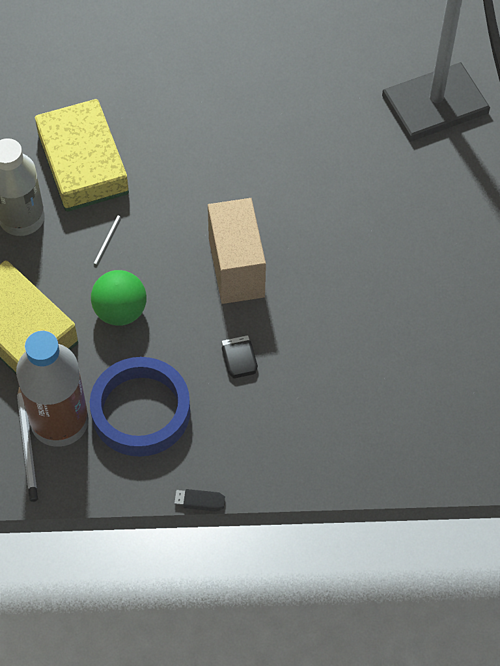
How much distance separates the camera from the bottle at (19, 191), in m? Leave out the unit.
1.54

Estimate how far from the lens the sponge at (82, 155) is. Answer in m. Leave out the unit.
1.61

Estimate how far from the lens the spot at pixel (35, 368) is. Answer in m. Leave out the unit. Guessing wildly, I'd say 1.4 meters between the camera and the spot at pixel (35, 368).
1.37

